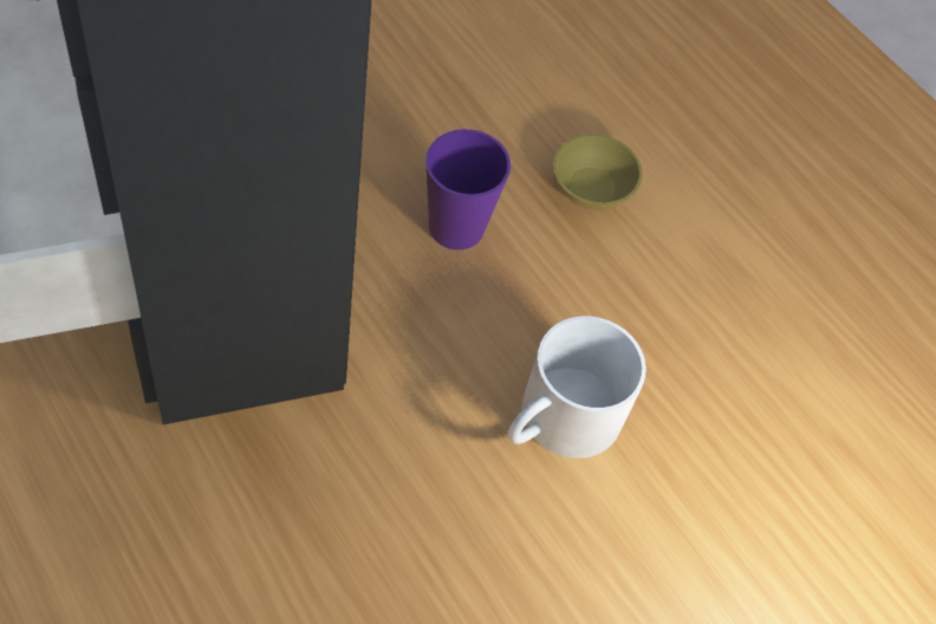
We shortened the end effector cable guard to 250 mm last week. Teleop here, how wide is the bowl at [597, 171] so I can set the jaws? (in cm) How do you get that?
Depth: about 128.8 cm
Edge pixels: (566, 141), (626, 200)
Size in the image = sqrt((626 - 566)^2 + (200 - 141)^2) = 84 px
Focal length: about 1290 px
True size = depth * size in the image / focal length = 128.8 * 84 / 1290 = 8.4 cm
